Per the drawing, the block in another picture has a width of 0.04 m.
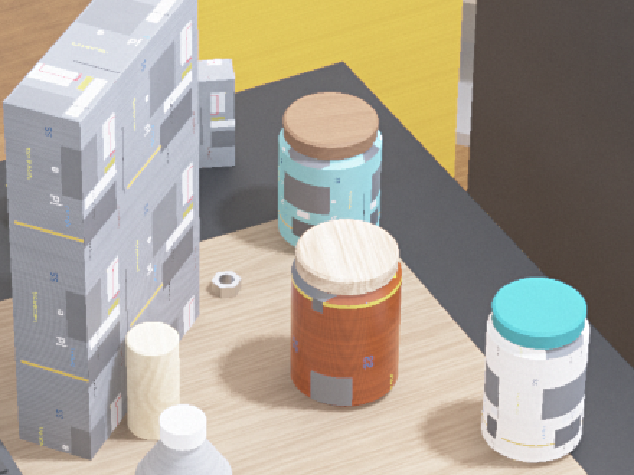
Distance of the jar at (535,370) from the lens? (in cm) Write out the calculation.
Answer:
Real size ≈ 7.1 cm
Endpoints: (484, 366), (586, 374)
Size in pixels = √((586 - 484)² + (374 - 366)²) = 102 px
Focal length ≈ 3530 px
Depth = focal length · real size / size in pixels = 3530 · 7.1 / 102 = 245.7 cm
